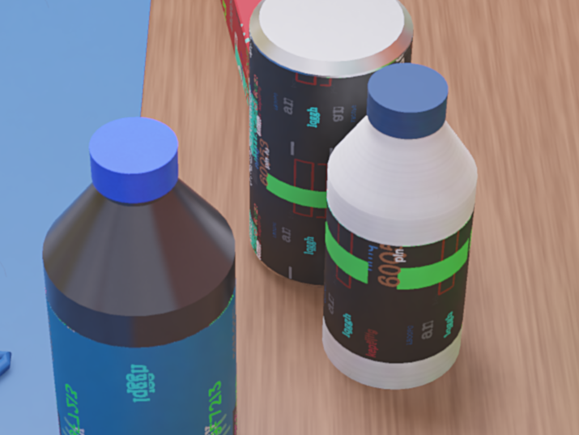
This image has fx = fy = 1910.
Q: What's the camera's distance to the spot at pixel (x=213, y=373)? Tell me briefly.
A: Its depth is about 27.2 inches.
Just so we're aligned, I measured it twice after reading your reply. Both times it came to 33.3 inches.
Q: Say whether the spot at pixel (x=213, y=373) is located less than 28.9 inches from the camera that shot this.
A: no
